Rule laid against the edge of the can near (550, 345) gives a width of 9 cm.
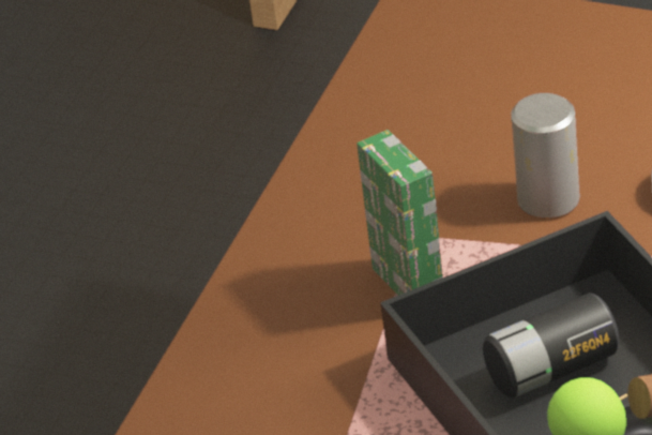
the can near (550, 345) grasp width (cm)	9
